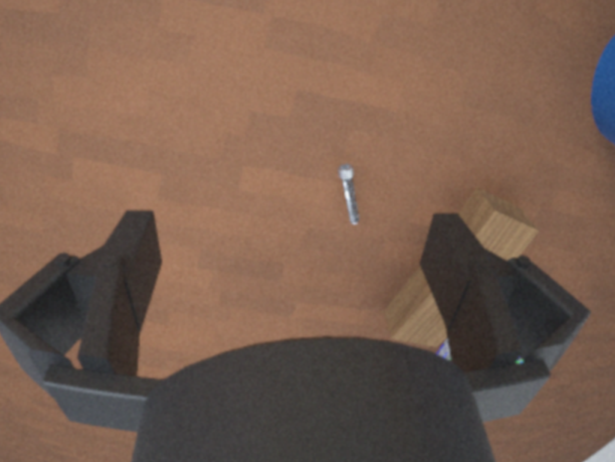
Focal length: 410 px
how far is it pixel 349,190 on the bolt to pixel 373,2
About 0.107m.
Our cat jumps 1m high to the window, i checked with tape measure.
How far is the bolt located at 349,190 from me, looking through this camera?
About 0.241m.
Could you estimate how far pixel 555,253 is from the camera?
About 0.306m.
